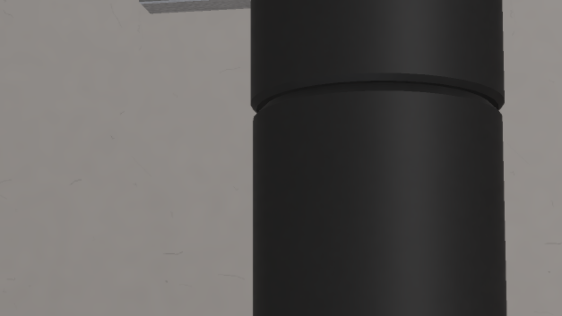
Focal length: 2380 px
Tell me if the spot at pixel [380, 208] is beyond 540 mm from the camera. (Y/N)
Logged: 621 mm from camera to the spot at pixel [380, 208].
Y.
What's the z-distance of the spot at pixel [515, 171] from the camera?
1503 mm.
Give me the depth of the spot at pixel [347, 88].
631 mm.
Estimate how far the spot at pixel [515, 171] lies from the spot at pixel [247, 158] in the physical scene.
174 mm.
